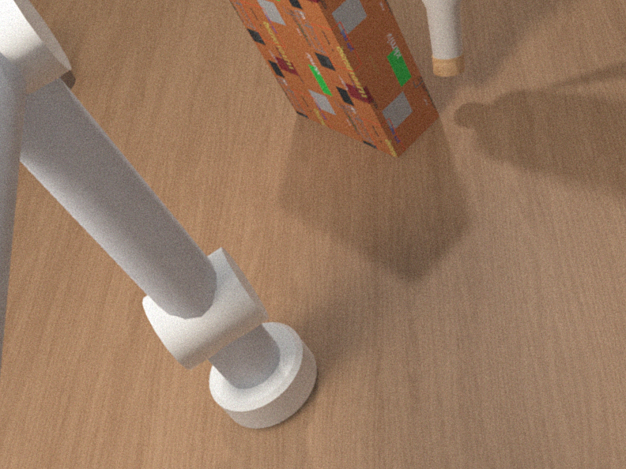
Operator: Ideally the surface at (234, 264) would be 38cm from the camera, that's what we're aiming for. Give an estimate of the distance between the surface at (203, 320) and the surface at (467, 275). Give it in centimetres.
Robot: Roughly 22.6cm.
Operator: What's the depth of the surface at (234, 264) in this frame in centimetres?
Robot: Approximately 69.8cm.
